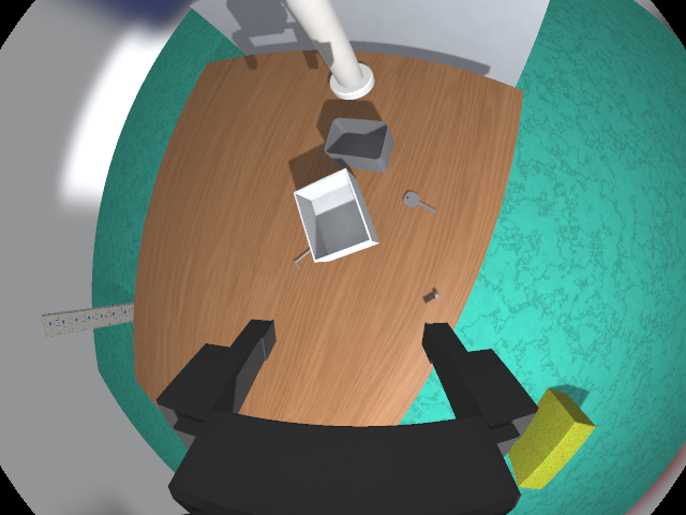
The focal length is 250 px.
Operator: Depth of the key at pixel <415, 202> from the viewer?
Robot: roughly 38.9 centimeters
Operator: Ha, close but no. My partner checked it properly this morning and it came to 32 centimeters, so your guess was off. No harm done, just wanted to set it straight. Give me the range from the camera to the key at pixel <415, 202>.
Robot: 32 centimeters
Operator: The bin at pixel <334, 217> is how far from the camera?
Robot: roughly 35.6 centimeters
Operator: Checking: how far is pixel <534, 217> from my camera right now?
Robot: roughly 85.5 centimeters
